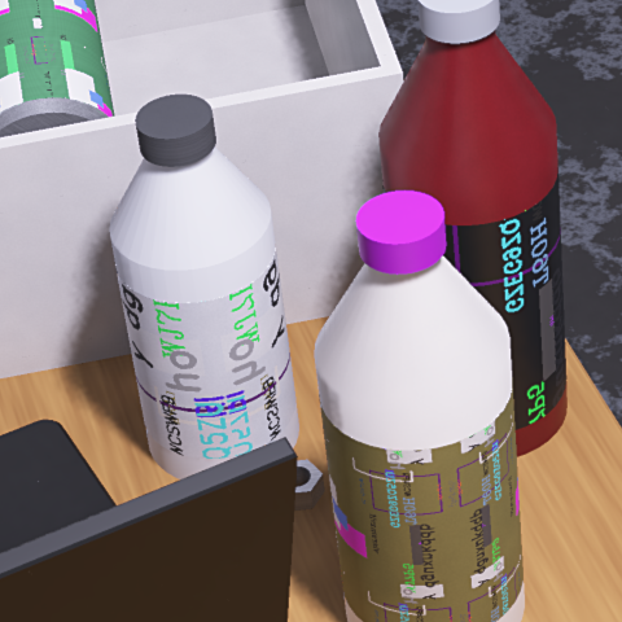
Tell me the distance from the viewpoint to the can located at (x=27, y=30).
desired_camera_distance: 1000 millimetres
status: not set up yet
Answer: approximately 1148 millimetres
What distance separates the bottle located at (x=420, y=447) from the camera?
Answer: approximately 893 millimetres
